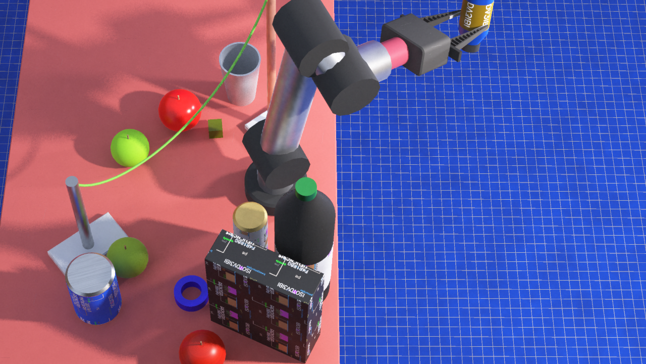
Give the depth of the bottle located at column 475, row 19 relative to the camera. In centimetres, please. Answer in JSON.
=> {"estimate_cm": 198}
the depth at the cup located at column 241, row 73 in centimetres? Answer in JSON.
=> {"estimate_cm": 223}
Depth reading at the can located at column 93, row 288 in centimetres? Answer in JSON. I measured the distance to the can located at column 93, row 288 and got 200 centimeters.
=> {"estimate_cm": 200}
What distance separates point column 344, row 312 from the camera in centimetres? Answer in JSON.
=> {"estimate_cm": 295}
